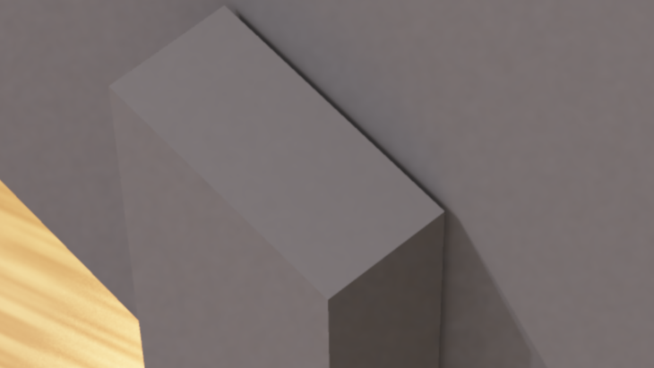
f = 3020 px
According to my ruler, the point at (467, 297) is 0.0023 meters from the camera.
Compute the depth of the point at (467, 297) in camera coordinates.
That 0.0023 meters doesn't fit this picture. I'd estimate 0.505 meters.
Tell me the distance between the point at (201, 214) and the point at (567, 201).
about 0.076 meters
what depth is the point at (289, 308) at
about 0.494 meters
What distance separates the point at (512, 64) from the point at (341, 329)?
about 0.069 meters
